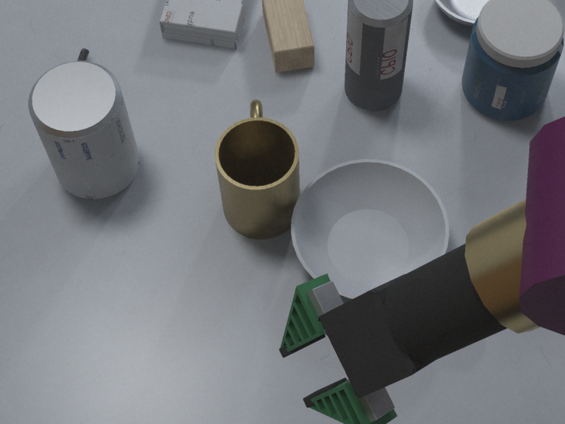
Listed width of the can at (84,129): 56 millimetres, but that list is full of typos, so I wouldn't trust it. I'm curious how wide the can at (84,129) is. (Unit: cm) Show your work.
Distance from the camera ≈ 85.9 cm
Edge pixels: (42, 142), (129, 117)
Apparent size = √((129 − 42)² + (142 − 117)²) = 91 px
Focal length ≈ 1060 px
Physical size = distance from the camera × apparent size ÷ focal length = 85.9 × 91 ÷ 1060 = 7.4 cm
